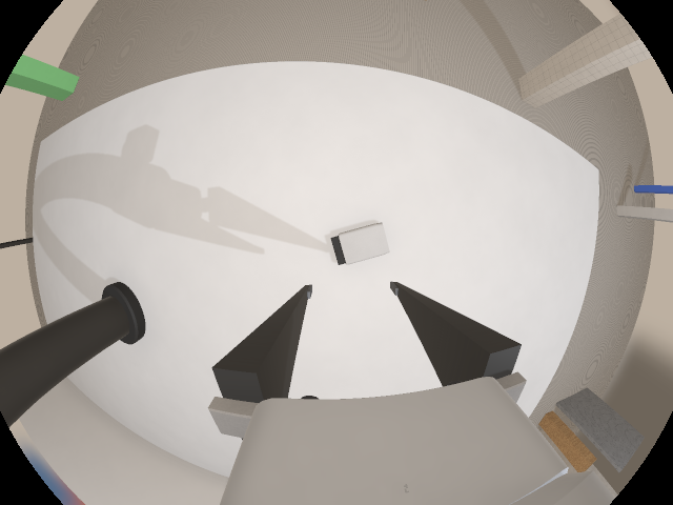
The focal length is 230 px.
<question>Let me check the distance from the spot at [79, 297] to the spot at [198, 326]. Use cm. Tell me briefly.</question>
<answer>I get 31.8cm.</answer>
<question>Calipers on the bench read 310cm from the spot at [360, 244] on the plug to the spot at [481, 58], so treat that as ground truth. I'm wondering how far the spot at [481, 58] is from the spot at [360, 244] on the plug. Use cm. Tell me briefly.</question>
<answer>I get 310cm.</answer>
